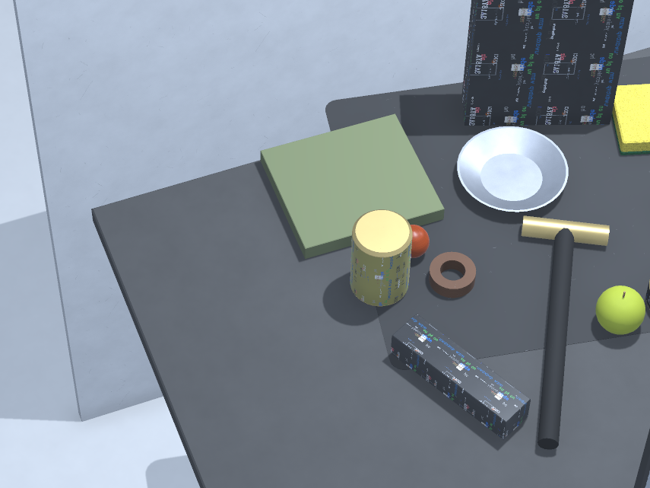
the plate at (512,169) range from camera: 2.61 m
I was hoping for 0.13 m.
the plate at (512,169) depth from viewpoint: 2.61 m
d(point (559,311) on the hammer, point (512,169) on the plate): 0.25 m
